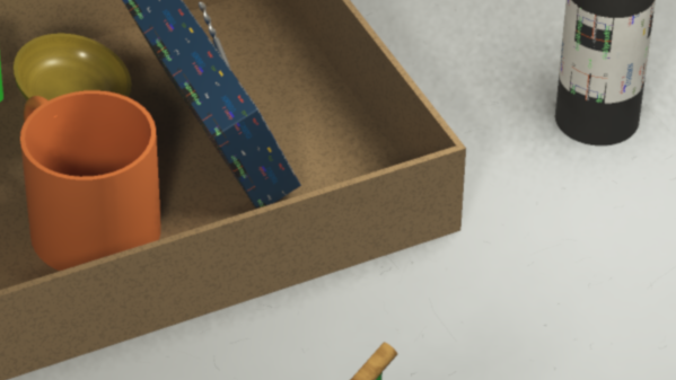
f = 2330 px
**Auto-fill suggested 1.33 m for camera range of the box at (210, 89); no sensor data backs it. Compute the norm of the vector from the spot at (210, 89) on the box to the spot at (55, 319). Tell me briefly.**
About 0.2 m apart.

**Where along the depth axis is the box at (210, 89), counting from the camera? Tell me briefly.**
The depth is 1.55 m.

